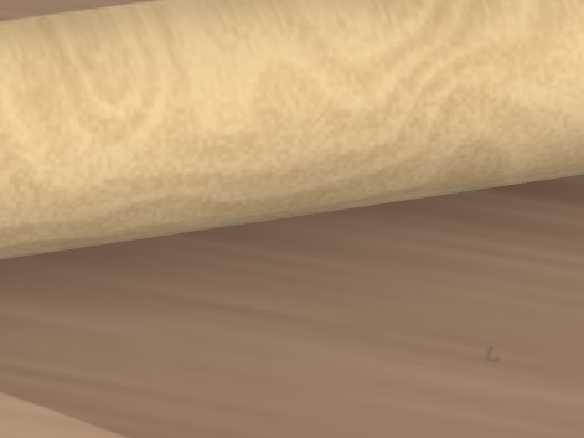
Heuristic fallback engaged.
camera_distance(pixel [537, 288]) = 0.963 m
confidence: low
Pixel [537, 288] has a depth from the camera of 0.343 m.
